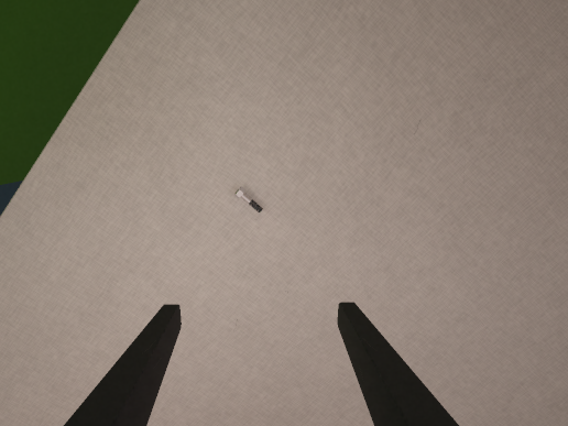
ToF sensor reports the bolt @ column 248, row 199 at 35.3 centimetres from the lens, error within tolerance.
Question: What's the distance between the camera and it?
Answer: 35.3 centimetres.

